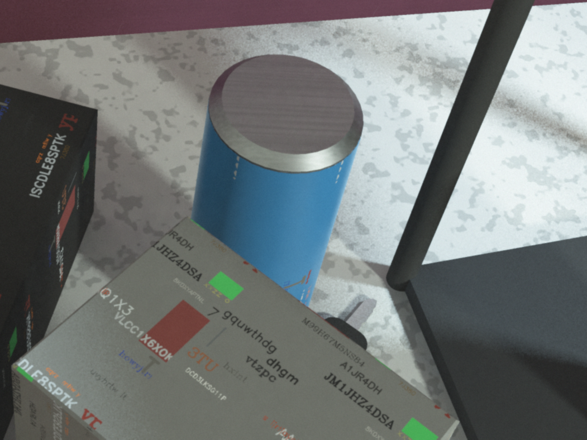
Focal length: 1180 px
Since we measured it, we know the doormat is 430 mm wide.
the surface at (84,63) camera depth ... 573 mm
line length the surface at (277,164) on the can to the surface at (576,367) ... 191 mm
